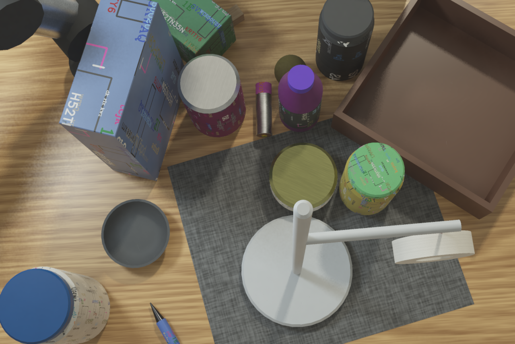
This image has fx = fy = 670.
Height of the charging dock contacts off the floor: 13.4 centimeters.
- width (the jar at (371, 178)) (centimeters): 6.7
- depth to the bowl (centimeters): 85.3
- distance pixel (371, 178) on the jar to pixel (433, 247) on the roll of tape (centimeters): 19.7
